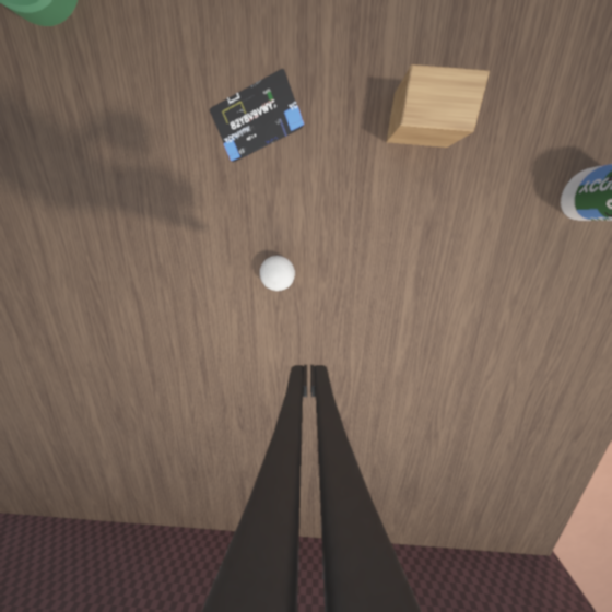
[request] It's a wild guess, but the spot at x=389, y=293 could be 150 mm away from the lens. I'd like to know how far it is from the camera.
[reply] 312 mm.
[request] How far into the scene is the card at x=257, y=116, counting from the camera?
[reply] 259 mm.
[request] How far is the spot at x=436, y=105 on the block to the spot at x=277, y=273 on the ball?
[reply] 202 mm.
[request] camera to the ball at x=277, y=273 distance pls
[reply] 272 mm.
